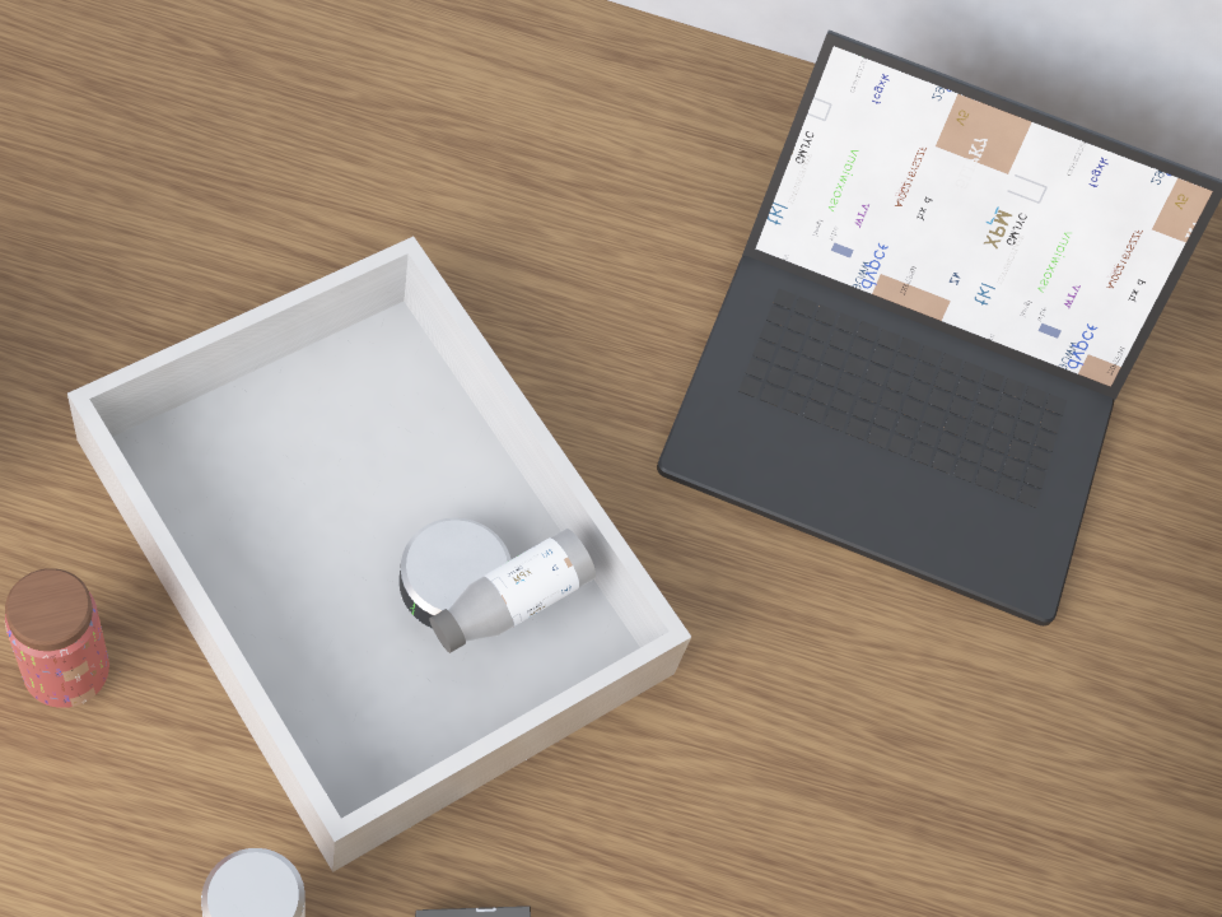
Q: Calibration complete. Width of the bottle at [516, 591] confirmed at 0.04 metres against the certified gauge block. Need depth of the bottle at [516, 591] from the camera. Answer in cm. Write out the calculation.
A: Real size ≈ 4.0 cm (your figure)
Edge pixels: (496, 568), (526, 618)
Size in the image = sqrt((526 - 496)^2 + (618 - 568)^2) = 58 px
Focal length ≈ 1940 px
Distance = focal length * real size / size in the image = 1940 * 4.0 / 58 = 133.8 cm
